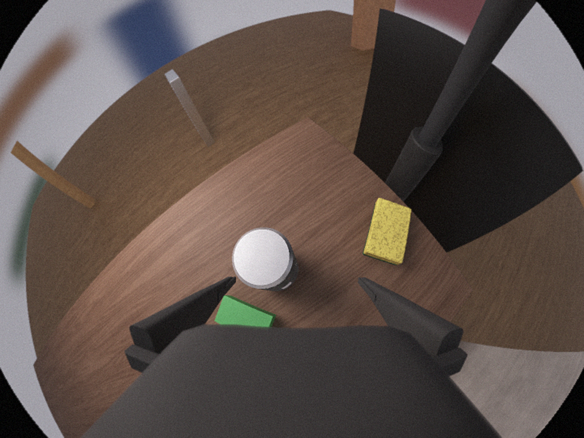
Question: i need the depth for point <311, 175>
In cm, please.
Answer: 39.2cm

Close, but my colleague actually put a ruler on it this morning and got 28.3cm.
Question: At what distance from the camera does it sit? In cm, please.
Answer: 28.3cm

